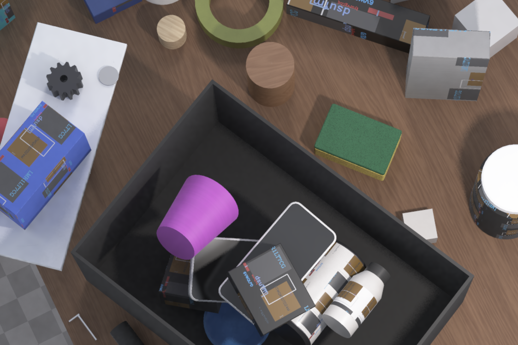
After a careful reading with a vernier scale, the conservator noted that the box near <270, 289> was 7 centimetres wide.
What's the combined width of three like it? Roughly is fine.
21 centimetres
